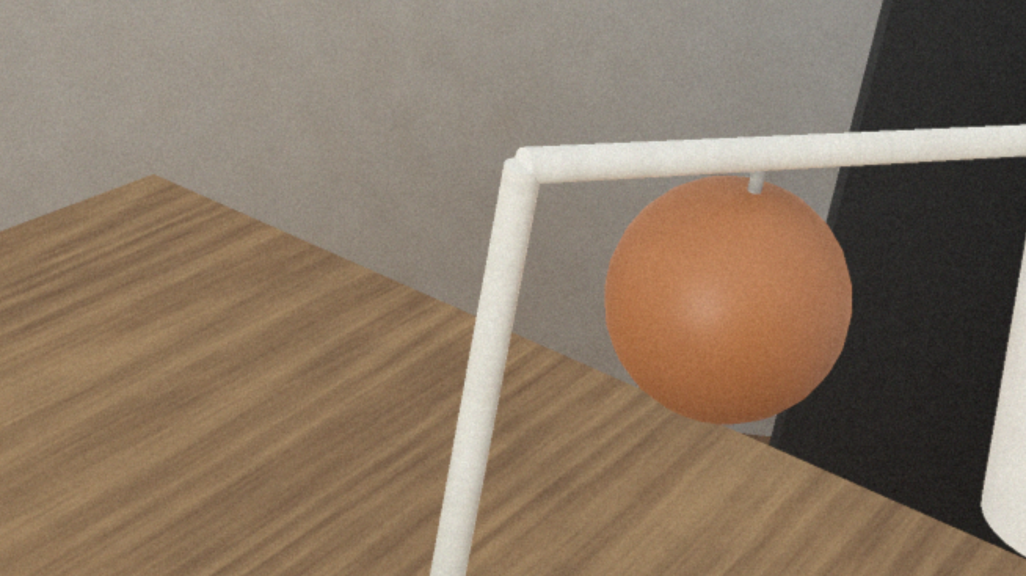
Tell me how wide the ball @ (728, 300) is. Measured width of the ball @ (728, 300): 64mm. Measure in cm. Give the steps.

True size ≈ 6.4 cm, as given
Answer: 6.4 cm
